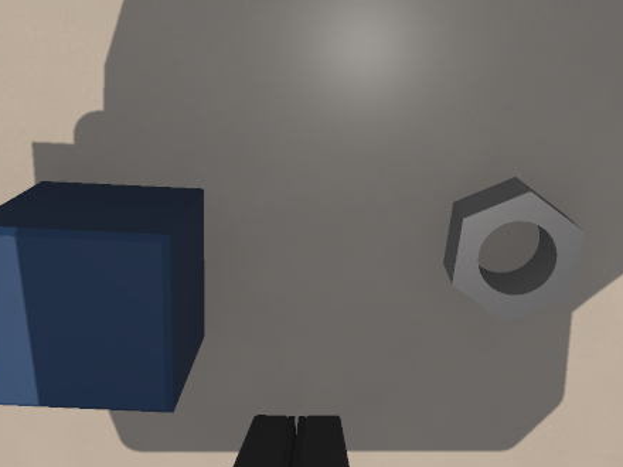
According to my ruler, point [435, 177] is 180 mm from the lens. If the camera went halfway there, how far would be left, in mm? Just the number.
90

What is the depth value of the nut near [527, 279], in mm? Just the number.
179

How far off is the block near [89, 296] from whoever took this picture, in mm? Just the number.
148

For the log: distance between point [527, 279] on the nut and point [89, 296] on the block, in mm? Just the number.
104

